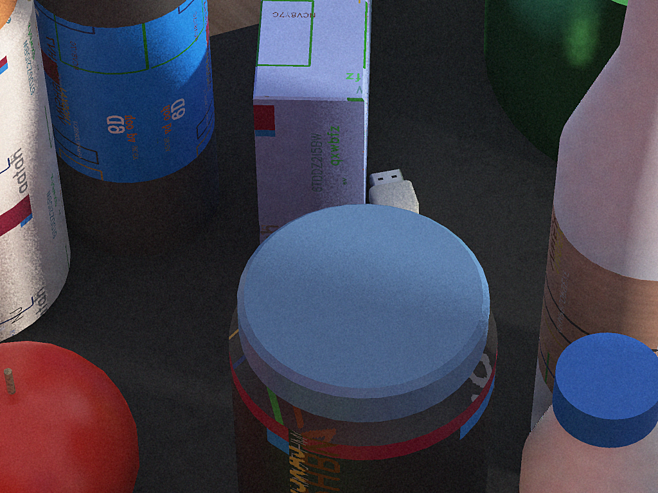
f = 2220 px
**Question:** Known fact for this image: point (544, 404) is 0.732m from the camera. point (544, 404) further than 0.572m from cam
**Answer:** Yes

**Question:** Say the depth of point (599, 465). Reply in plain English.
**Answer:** 0.613m from the camera.

